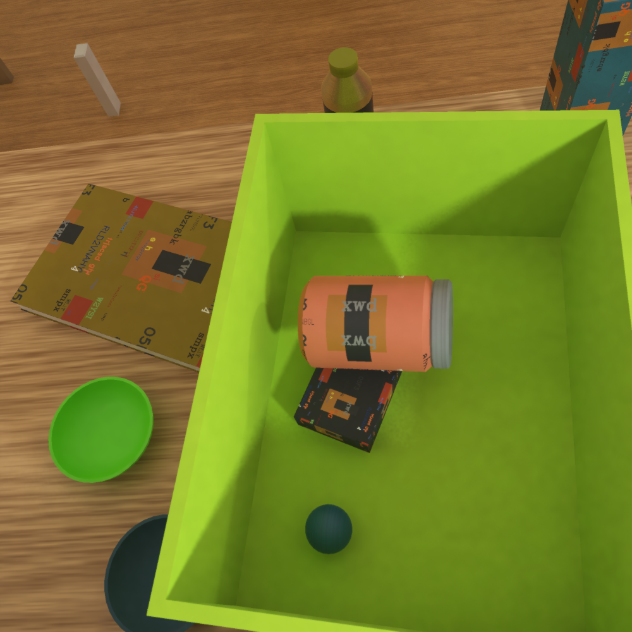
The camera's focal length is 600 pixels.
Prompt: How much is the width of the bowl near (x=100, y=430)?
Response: 0.103 m

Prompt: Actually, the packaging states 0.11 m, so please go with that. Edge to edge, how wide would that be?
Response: 0.11 m

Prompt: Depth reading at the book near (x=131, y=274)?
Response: 0.704 m

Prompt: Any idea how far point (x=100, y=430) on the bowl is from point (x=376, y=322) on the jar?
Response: 0.328 m

